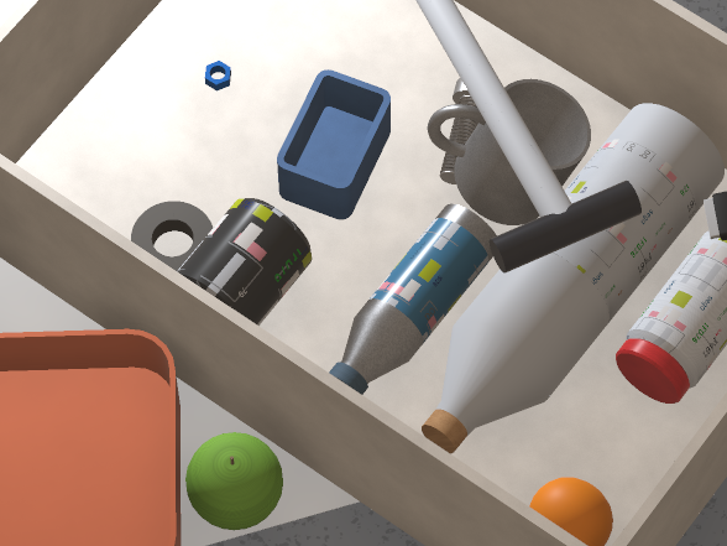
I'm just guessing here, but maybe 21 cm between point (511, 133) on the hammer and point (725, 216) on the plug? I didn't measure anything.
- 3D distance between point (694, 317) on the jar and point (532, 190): 16 cm
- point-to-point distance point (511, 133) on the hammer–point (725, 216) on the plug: 18 cm
